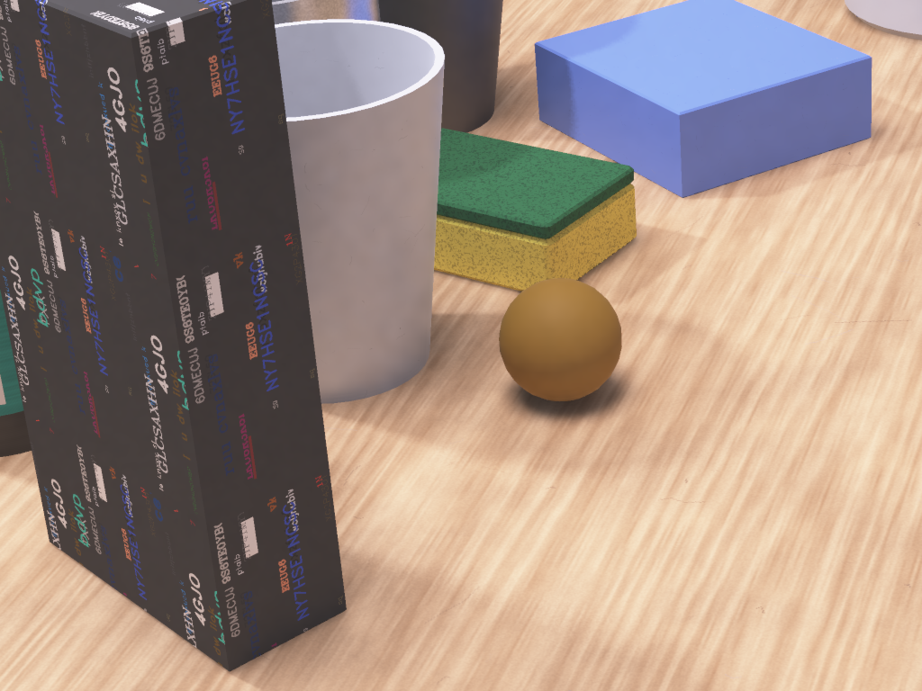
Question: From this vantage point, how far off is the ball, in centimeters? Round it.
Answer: 70

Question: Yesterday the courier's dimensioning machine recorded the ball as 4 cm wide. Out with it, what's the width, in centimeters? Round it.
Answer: 4

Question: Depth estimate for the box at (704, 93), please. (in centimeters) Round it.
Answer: 87

